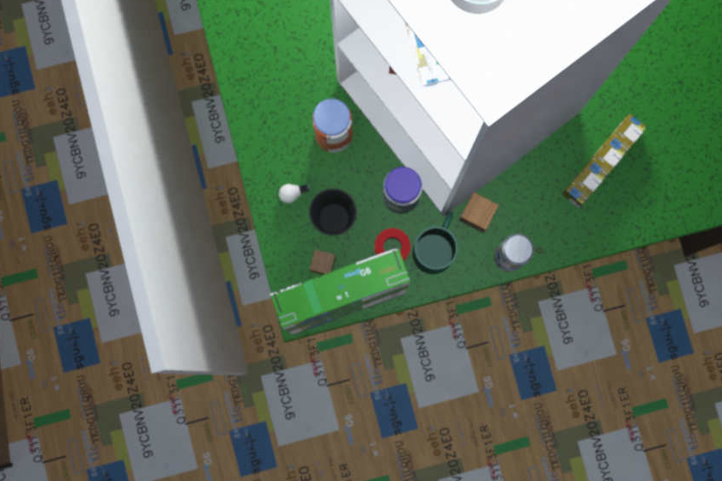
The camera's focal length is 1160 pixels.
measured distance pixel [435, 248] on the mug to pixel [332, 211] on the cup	19 cm
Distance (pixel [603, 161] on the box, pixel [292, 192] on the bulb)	55 cm
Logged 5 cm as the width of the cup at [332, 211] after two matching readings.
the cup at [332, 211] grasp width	5 cm
